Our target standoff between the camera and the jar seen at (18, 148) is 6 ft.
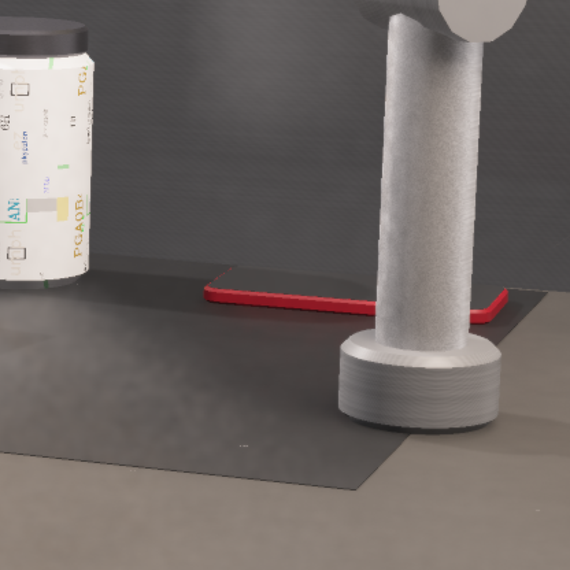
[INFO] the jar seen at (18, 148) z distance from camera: 5 ft
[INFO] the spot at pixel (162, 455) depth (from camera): 4 ft
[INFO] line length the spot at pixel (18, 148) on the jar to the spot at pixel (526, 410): 1 ft
